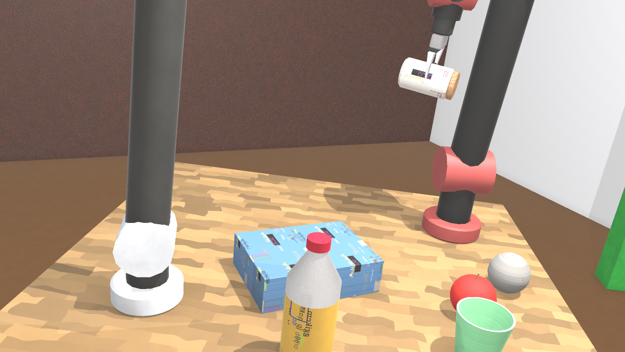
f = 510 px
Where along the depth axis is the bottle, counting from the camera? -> 610 millimetres.
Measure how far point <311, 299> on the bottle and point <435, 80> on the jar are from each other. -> 879 millimetres.
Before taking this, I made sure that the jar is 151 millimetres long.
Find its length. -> 151 millimetres.
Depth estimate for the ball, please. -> 872 millimetres.
